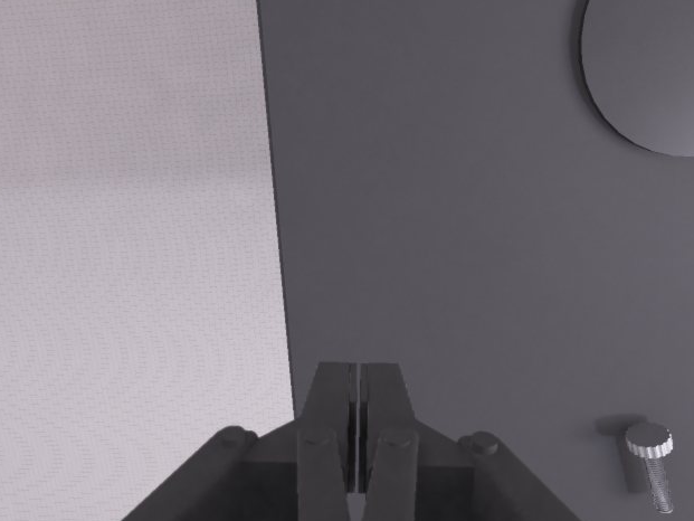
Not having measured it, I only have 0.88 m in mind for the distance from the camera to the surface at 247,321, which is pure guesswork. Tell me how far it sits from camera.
Around 1.11 m.
